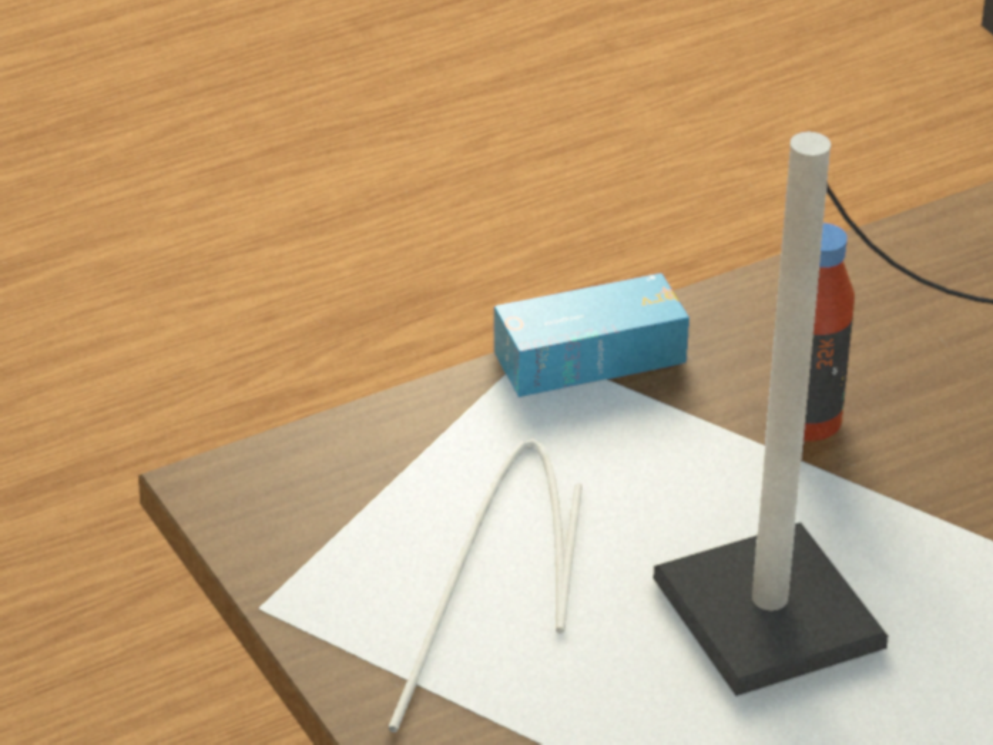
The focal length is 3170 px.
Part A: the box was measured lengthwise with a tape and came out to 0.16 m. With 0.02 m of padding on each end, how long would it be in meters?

0.2 m.

